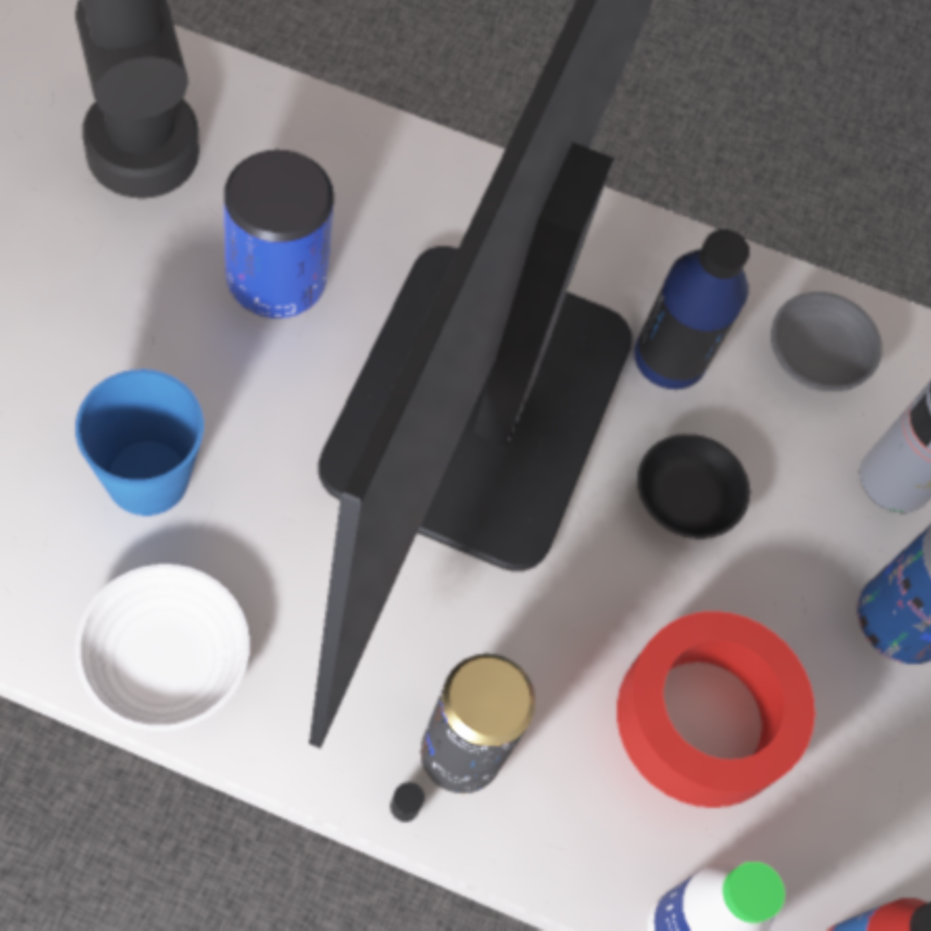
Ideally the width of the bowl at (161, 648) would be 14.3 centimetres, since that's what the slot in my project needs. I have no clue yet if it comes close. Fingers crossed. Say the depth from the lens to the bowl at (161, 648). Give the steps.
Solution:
True span ≈ 10.6 cm
Opposite edges: (102, 707), (221, 588)
Apparent span = √((221 - 102)² + (707 - 588)²) = 168 px
Focal length ≈ 1520 px
Depth = focal length · true span / apparent span = 1520 · 10.6 / 168 = 95.9 cm
